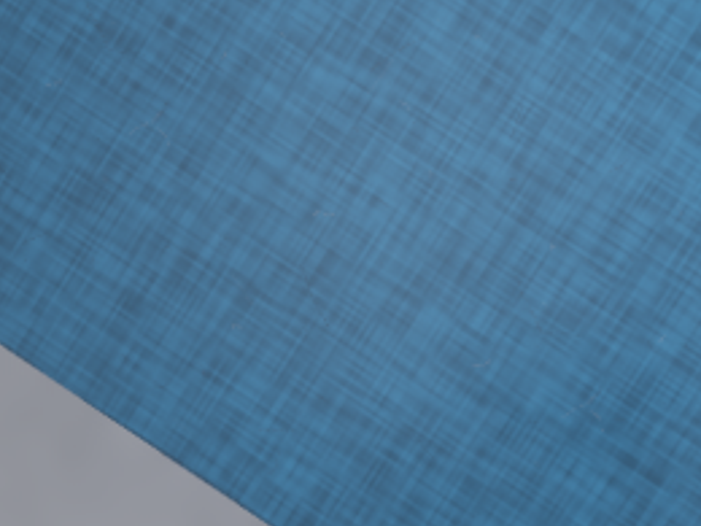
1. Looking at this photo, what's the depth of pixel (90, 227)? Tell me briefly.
I'd say 12.3 inches.
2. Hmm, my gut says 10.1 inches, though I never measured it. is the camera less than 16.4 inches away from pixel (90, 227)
yes
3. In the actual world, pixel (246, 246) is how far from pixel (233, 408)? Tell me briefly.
Estimated: 2 inches.
